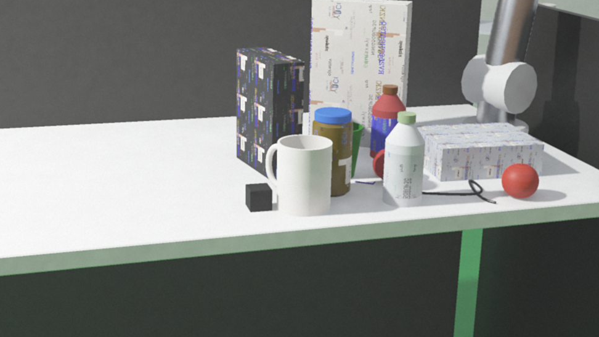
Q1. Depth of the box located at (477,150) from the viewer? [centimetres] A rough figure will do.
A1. 161 cm.

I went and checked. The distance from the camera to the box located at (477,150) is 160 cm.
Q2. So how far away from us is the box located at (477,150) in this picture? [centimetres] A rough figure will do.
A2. 160 cm.

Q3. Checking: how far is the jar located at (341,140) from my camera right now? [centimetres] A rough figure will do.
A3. 148 cm.

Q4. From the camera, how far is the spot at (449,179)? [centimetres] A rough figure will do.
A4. 160 cm.

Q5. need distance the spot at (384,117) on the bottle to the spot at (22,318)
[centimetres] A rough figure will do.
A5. 94 cm.

